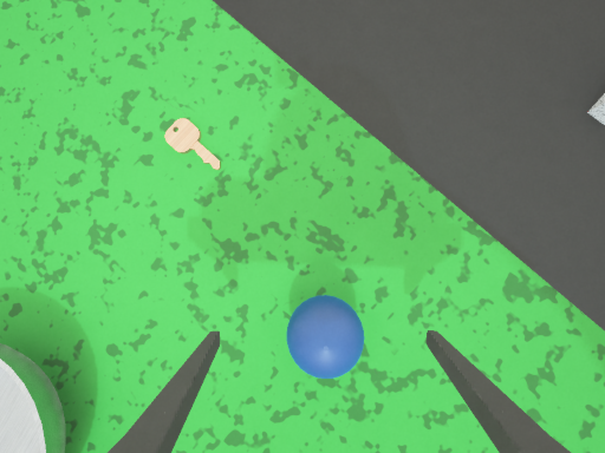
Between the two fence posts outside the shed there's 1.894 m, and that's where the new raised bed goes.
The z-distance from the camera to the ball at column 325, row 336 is 0.129 m.
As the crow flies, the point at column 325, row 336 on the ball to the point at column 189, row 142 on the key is 0.154 m.
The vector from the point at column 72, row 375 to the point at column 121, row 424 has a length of 0.046 m.
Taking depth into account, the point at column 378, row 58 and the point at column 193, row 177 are 1.231 m apart.
